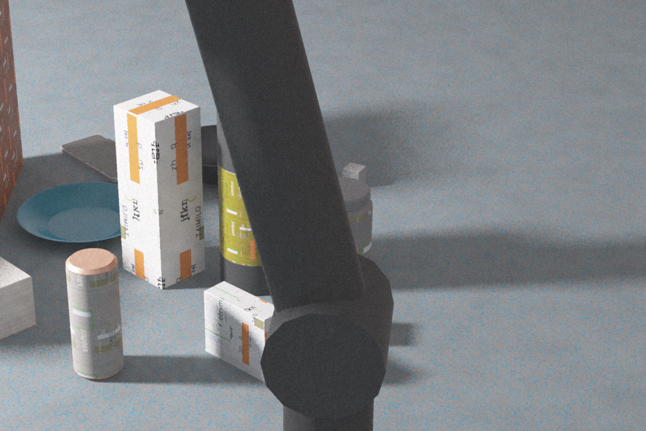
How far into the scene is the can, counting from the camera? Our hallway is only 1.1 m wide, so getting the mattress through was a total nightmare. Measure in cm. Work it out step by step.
True span ≈ 14.1 cm
Edge pixels: (90, 248), (98, 379)
Apparent span = √((98 - 90)² + (379 - 248)²) = 131 px
Focal length ≈ 1440 px
Distance = focal length · true span / apparent span = 1440 · 14.1 / 131 = 155.0 cm
